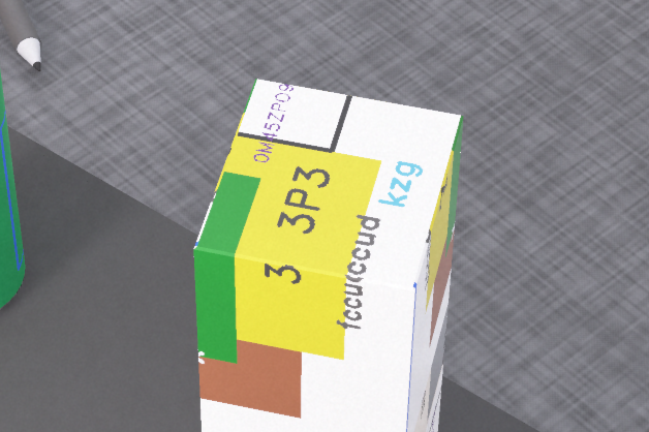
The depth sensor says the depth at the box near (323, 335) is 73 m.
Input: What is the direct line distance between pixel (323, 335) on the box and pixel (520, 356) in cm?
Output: 49.5 cm
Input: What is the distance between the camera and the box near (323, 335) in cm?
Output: 73 m can't be right. It looks like about 73.1 cm.
